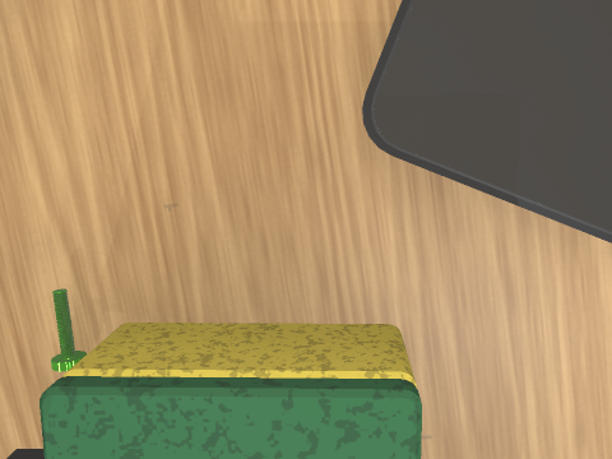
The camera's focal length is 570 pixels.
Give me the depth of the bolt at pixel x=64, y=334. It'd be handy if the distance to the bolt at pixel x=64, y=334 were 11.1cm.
12.4cm
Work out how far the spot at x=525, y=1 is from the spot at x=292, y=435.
8.8cm
